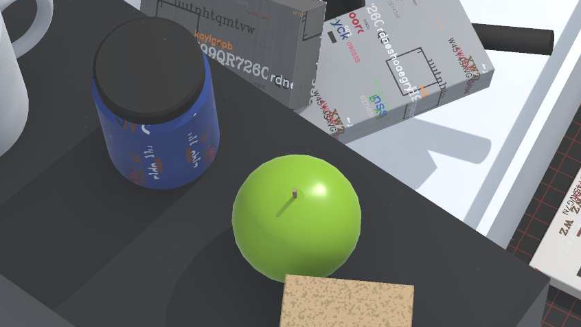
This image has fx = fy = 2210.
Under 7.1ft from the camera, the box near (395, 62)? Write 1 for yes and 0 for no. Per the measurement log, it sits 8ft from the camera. 0
